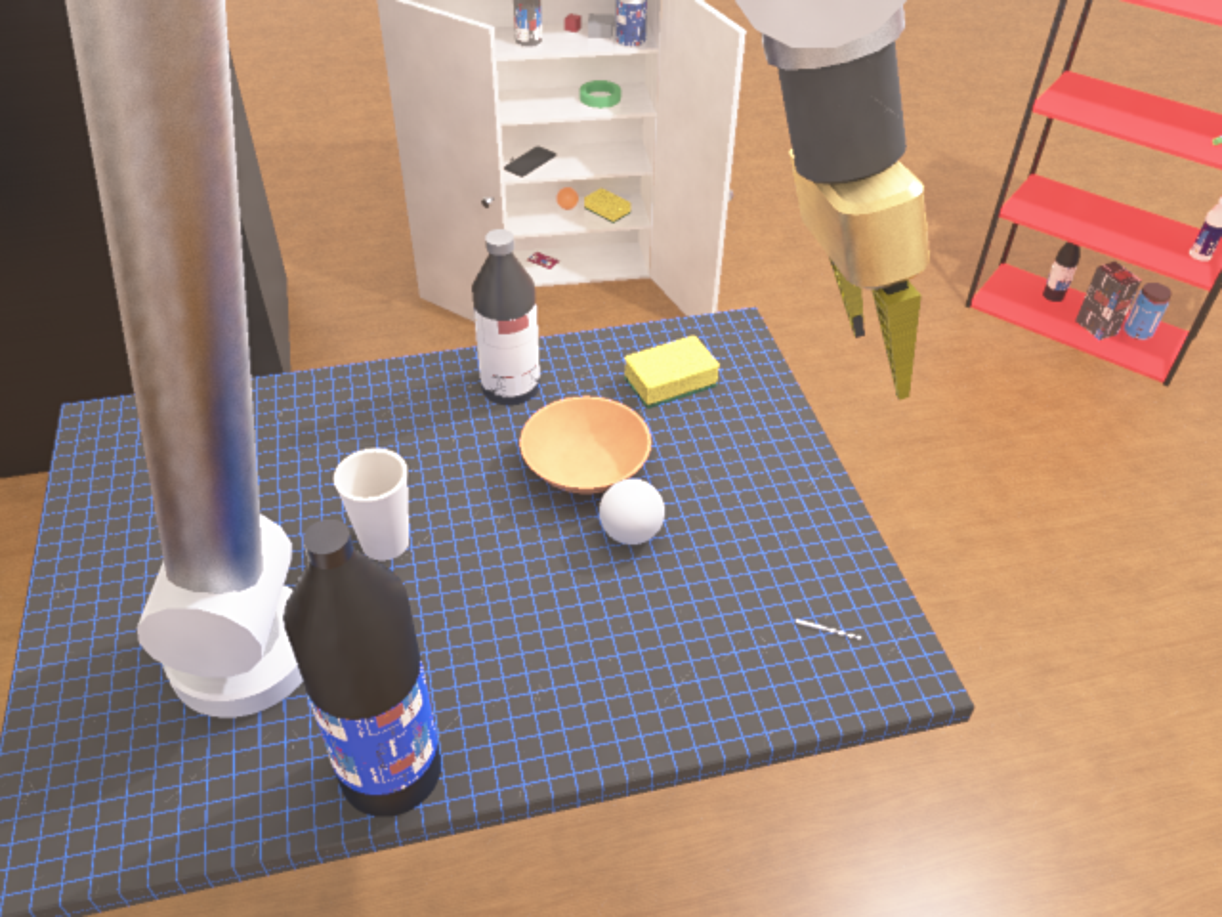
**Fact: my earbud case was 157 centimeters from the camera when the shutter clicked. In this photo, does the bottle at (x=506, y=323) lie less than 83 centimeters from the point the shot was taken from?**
Nope

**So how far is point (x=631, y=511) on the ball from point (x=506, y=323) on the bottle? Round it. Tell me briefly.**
Somewhere around 26 centimeters.

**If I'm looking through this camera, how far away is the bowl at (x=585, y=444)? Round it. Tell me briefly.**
120 centimeters from the camera.

